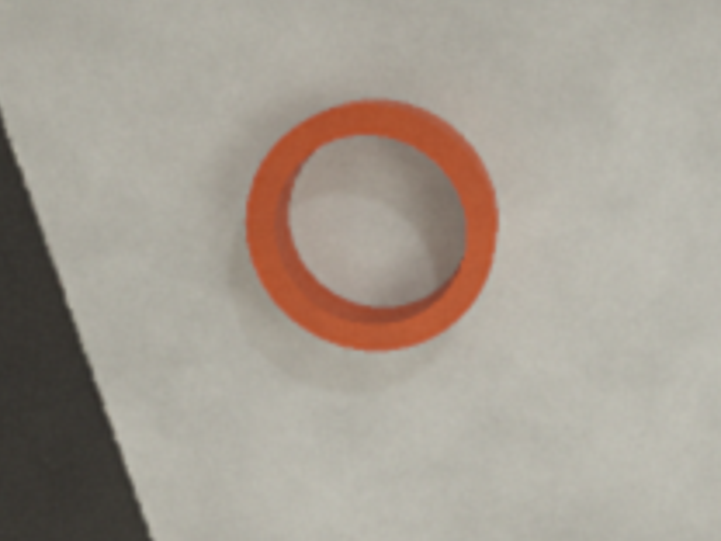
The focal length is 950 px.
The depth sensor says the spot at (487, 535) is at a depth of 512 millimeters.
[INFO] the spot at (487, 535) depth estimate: 512 millimeters.
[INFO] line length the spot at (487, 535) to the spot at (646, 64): 263 millimeters.
